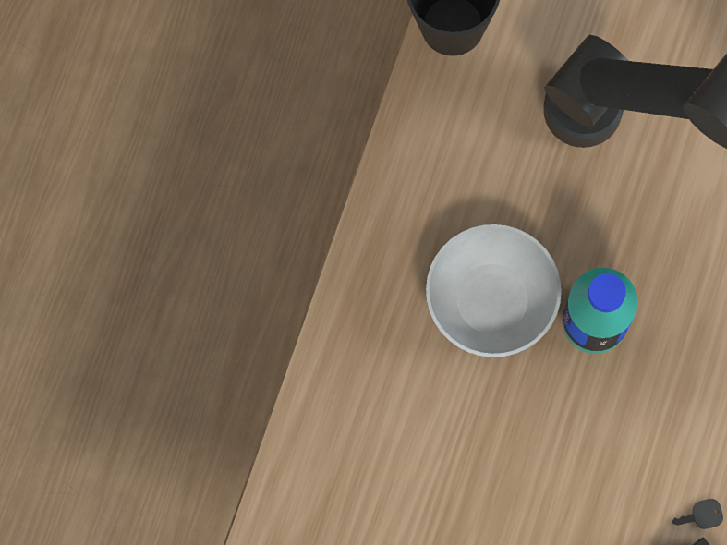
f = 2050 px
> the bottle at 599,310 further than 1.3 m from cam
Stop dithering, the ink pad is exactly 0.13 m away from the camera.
yes
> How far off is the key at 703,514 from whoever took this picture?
The z-distance from the camera to the key at 703,514 is 1.8 m.
